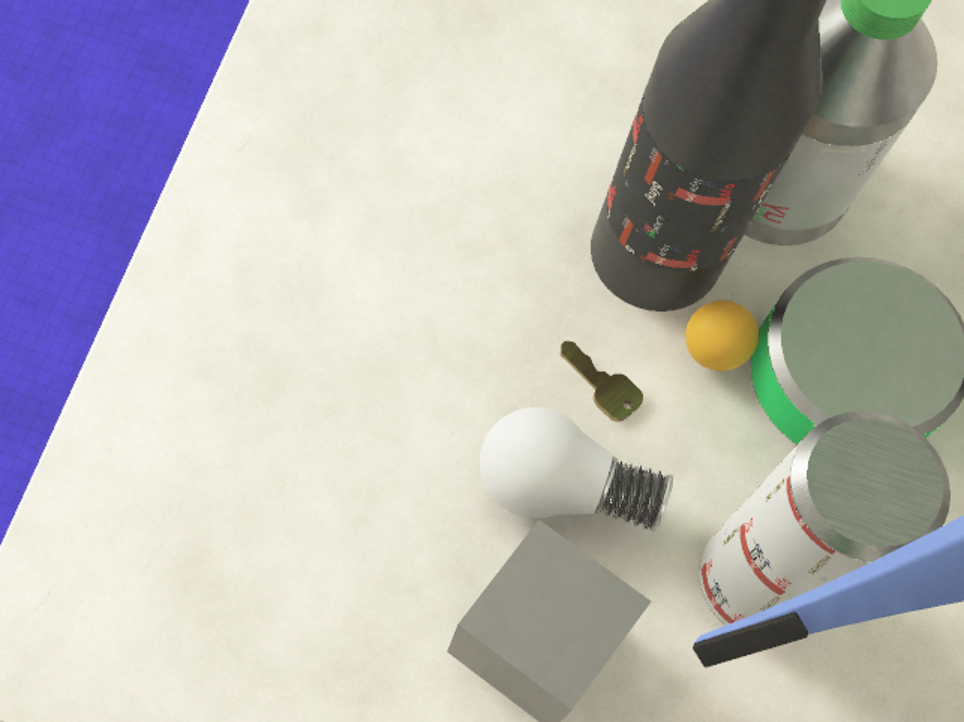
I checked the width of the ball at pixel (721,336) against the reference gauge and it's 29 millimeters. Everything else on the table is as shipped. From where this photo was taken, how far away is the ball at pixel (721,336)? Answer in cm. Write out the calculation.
Physical size ≈ 2.9 cm (from the question)
Edges: (690, 319), (753, 351)
Size in pixels = √((753 − 690)² + (351 − 319)²) = 71 px
Focal length ≈ 1450 px
Distance = focal length × physical size ÷ size in pixels = 1450 × 2.9 ÷ 71 = 59.2 cm
